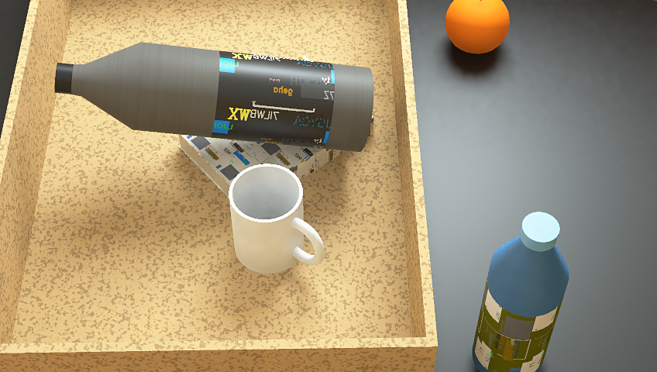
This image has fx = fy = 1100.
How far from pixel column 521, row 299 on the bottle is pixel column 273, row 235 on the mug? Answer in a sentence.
As the crow flies, pixel column 273, row 235 on the mug to pixel column 521, row 299 on the bottle is 25.6 cm.
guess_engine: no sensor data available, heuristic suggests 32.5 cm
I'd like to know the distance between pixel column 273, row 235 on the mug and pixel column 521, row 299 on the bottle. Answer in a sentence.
In the real scene, pixel column 273, row 235 on the mug and pixel column 521, row 299 on the bottle are separated by 25.6 cm, point to point.
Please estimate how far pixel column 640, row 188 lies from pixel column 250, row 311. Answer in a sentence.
The distance from pixel column 640, row 188 to pixel column 250, row 311 is 43.5 cm.
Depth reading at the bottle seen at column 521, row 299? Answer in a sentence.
The bottle seen at column 521, row 299 sits 91.1 cm from the camera.
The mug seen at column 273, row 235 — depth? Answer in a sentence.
The distance from the camera to the mug seen at column 273, row 235 is 104.8 cm.
